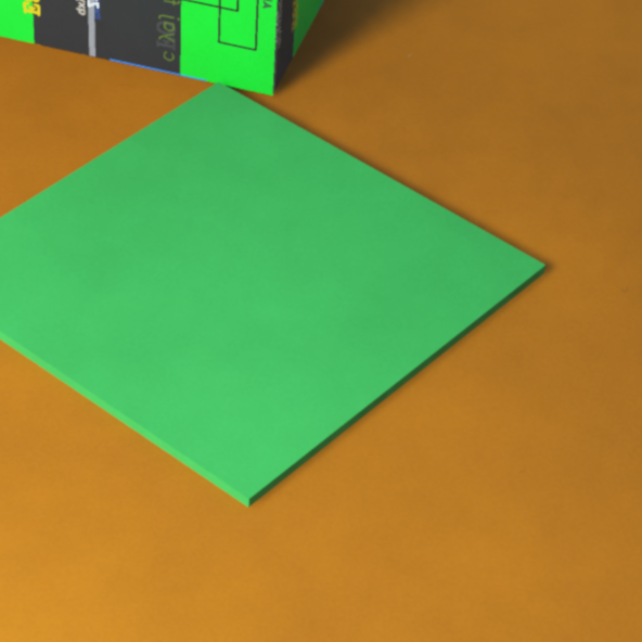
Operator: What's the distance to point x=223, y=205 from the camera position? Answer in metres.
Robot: 0.538 m
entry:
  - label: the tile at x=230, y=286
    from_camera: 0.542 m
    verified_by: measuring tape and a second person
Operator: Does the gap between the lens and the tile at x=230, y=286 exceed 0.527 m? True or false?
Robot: true
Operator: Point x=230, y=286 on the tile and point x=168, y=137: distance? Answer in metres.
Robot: 0.062 m
